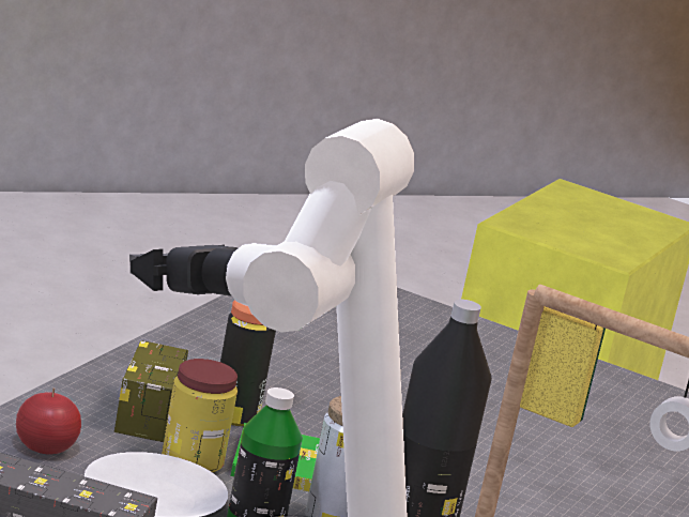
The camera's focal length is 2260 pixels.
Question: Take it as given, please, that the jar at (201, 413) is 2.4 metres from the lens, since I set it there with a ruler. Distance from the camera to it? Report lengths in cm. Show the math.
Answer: Distance = 240.0 cm (as stated)
So the depth is 240.0 cm.
